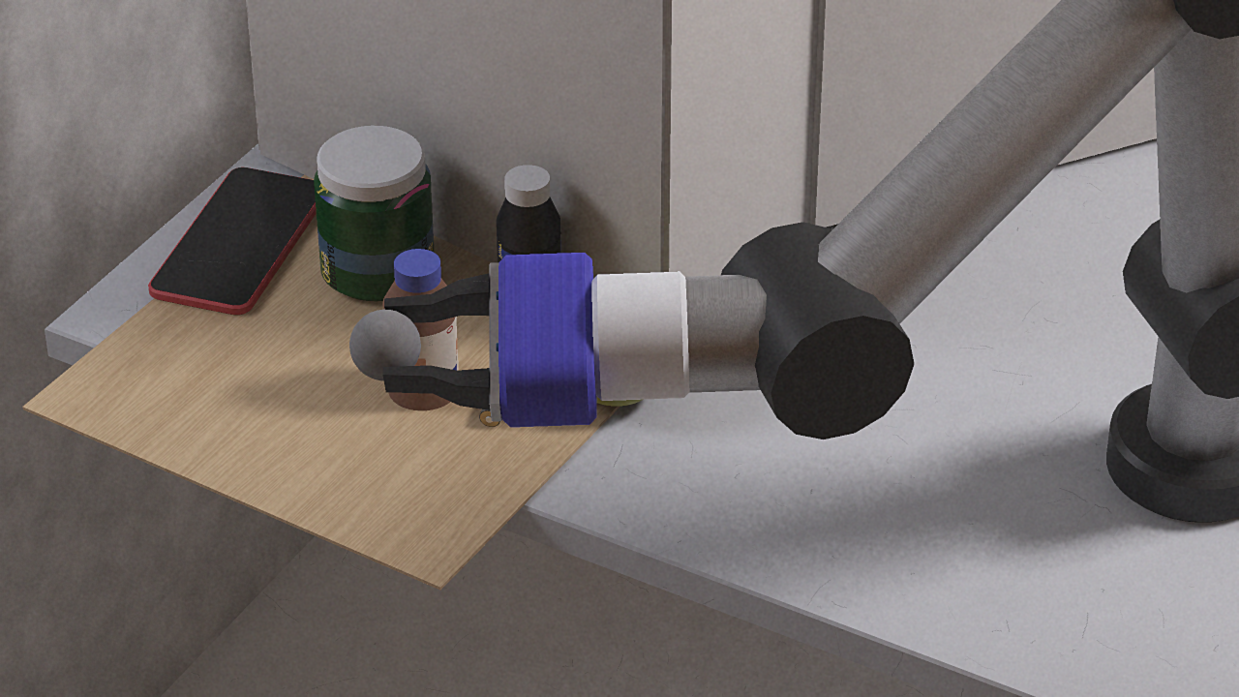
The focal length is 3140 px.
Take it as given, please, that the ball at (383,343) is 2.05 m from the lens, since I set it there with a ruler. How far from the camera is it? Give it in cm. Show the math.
Depth ≈ 205.0 cm (as stated)
Answer: 205.0 cm
